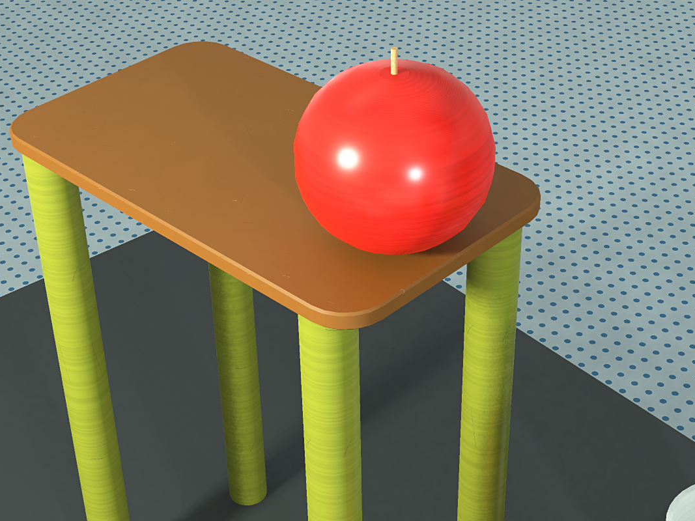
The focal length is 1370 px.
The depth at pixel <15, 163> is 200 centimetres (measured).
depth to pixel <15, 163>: 200 centimetres
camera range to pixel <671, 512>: 56 centimetres
